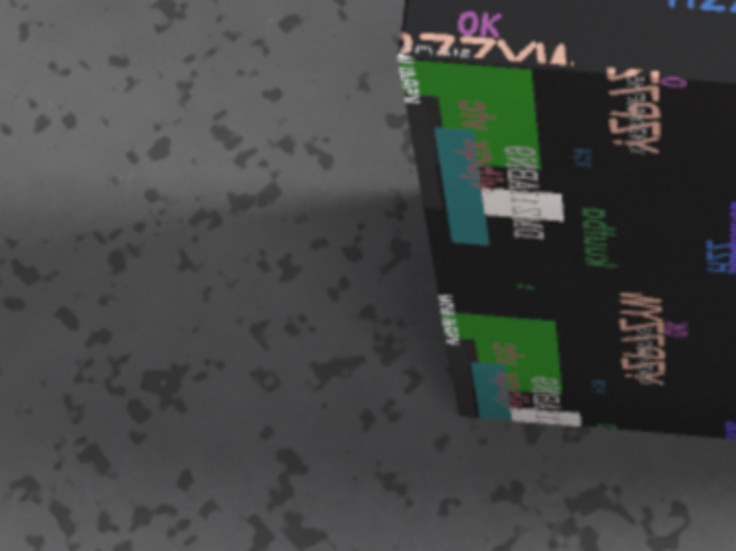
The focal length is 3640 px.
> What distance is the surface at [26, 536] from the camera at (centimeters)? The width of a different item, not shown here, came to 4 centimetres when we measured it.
Measured from the camera, the surface at [26, 536] is 89.4 centimetres away.
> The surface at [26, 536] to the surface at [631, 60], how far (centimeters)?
The direct distance between the surface at [26, 536] and the surface at [631, 60] works out to 25.5 centimetres.
